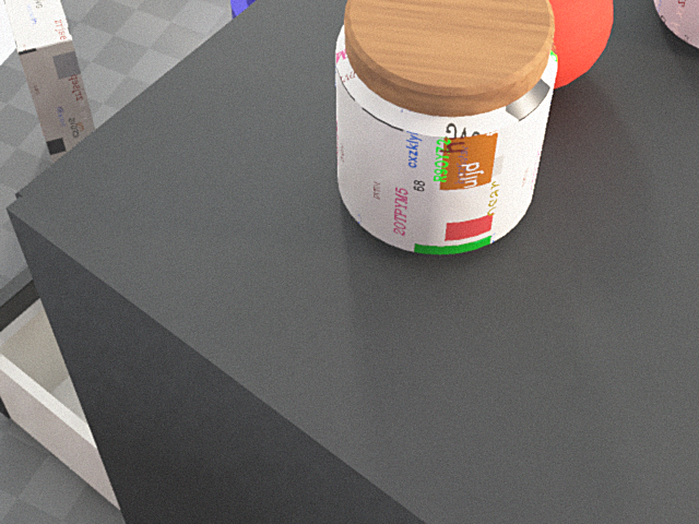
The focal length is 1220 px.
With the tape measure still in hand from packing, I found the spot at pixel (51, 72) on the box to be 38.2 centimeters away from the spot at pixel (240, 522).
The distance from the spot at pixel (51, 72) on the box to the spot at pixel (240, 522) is 38.2 centimeters.
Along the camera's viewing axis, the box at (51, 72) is 81.3 centimeters out.
